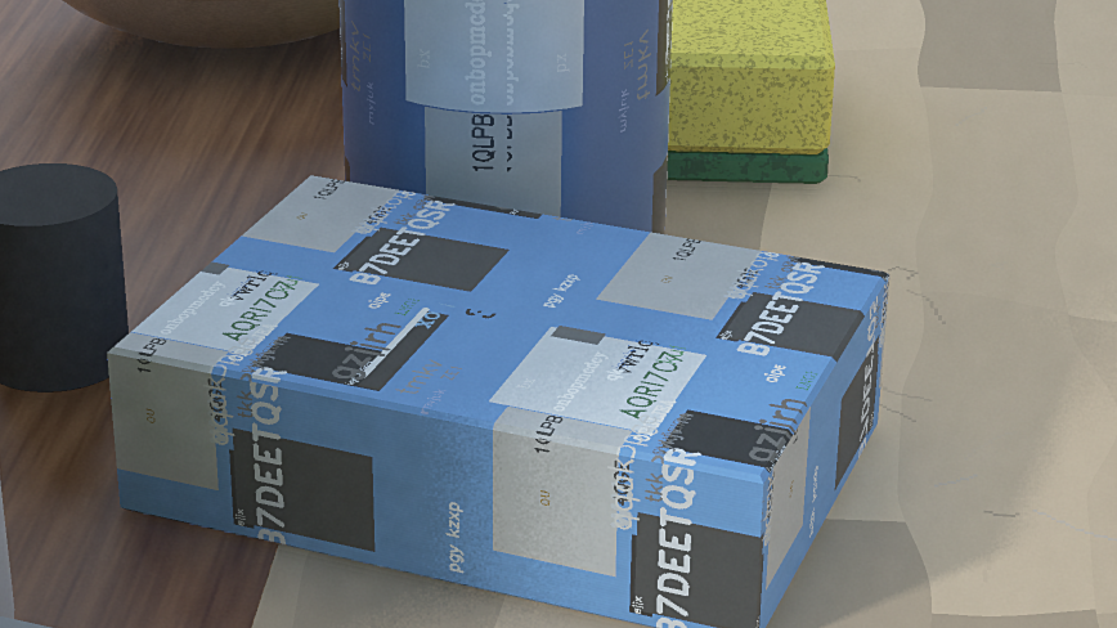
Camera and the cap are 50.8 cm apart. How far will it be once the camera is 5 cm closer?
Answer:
45.8 cm
